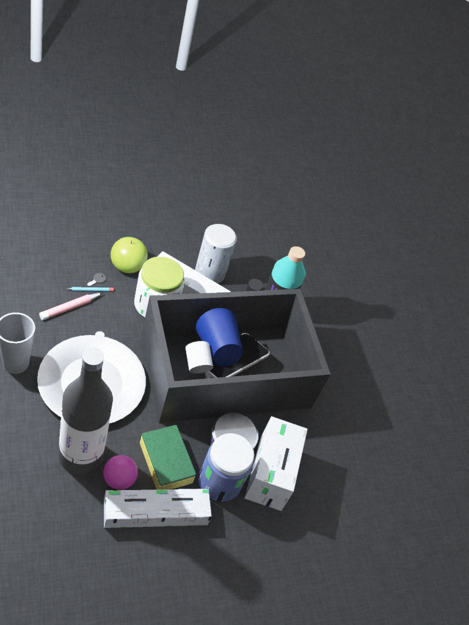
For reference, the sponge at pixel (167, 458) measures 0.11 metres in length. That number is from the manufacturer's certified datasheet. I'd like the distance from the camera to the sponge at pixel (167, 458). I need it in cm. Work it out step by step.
Physical size = 11.0 cm (from the question)
Edges: (157, 429), (178, 486)
Size in the image = sqrt((178 - 157)**2 + (486 - 429)**2) = 61 px
Focal length ~ 760 px
Depth = focal length * physical size / size in the image = 760 * 11.0 / 61 = 137.0 cm
